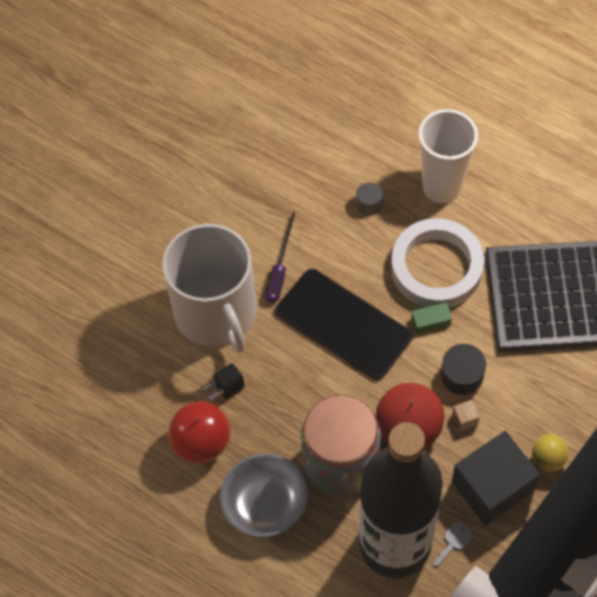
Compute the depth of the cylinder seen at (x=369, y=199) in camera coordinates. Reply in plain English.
Depth: 1.64m.

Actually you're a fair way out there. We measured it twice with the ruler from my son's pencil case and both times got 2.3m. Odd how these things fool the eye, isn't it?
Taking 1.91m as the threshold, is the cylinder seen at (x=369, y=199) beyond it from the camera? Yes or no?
yes

